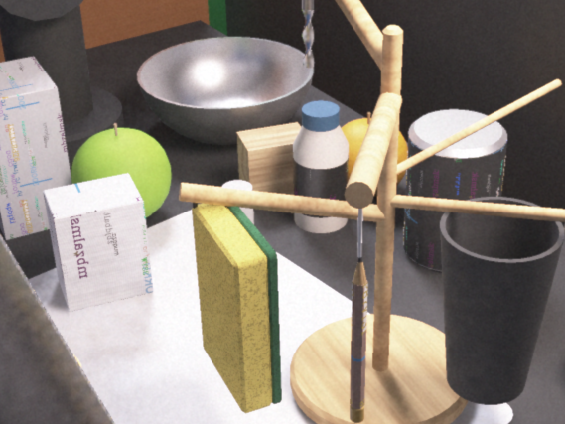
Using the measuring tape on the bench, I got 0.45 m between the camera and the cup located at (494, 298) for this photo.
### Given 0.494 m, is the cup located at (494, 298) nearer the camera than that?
yes

